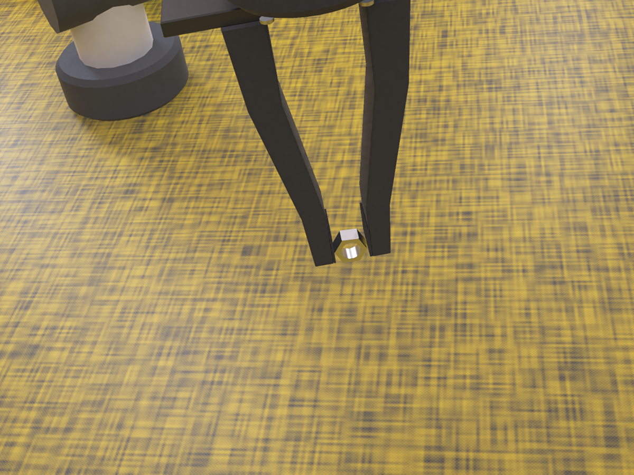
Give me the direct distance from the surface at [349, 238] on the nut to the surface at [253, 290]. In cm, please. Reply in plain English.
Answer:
13.1 cm or so.
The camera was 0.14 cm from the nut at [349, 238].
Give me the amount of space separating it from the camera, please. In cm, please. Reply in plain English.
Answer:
Roughly 38.5 cm. The 0.14 cm figure must have the wrong number or unit.
